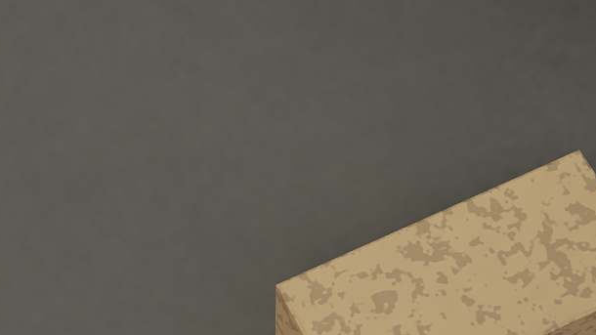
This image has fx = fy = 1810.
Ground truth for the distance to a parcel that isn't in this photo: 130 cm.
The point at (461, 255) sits 39.1 cm from the camera.
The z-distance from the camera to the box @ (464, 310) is 38.5 cm.
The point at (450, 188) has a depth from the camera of 43.6 cm.
